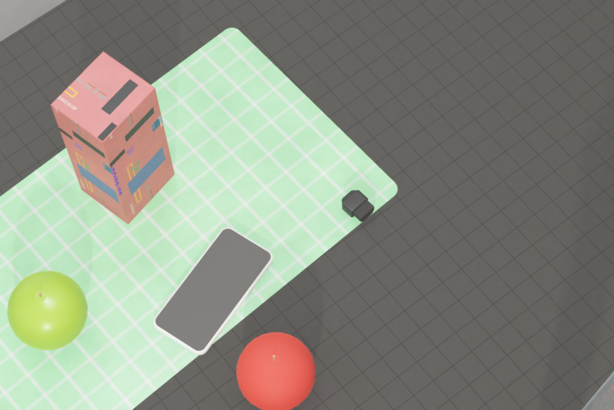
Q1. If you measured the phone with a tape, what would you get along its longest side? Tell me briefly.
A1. Looks like 0.14 m.

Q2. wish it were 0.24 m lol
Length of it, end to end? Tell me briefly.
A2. It comes to about 0.14 m.

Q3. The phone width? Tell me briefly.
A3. I'd say 0.07 m.

